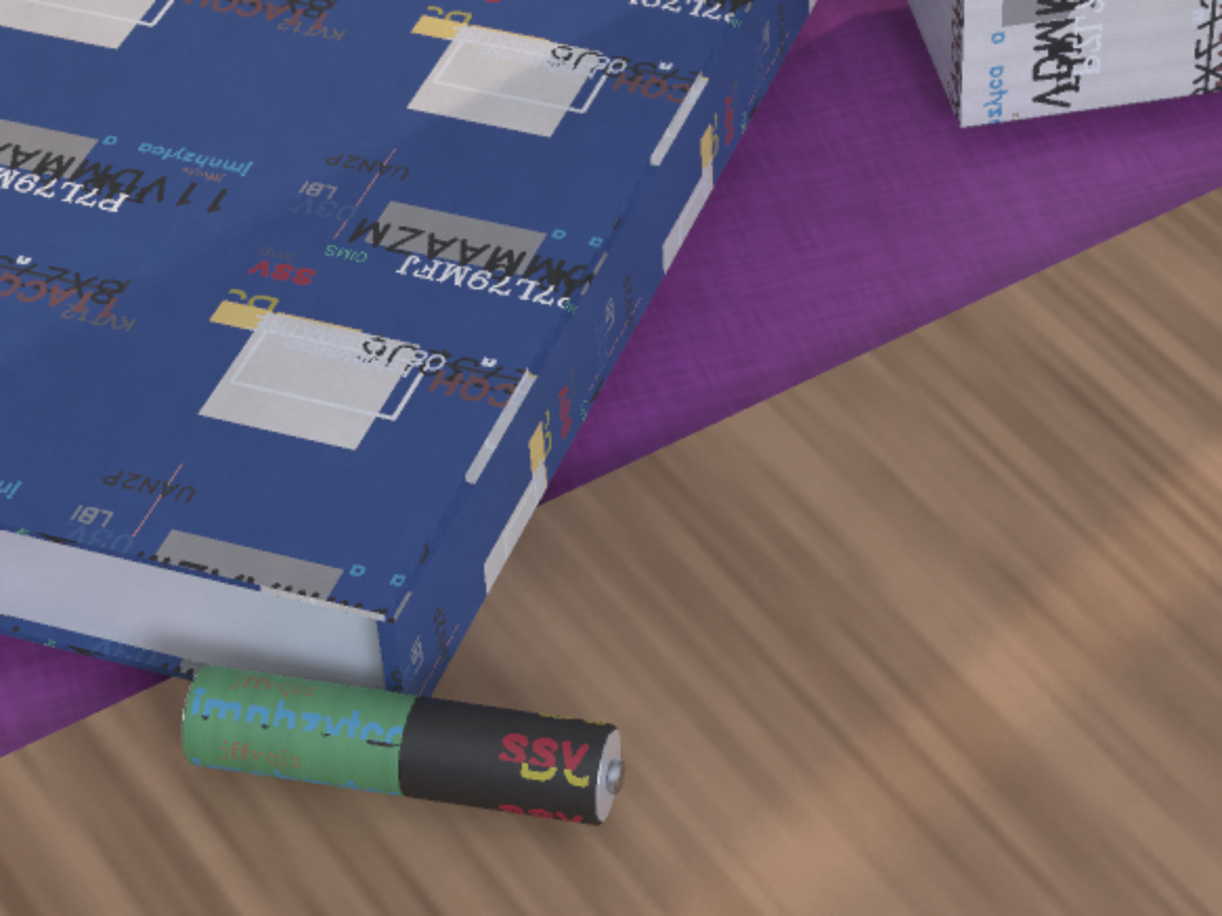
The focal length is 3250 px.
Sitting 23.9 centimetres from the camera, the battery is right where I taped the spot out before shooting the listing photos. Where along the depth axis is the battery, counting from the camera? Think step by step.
Distance ≈ 23.9 cm (given)
Answer: 23.9 cm
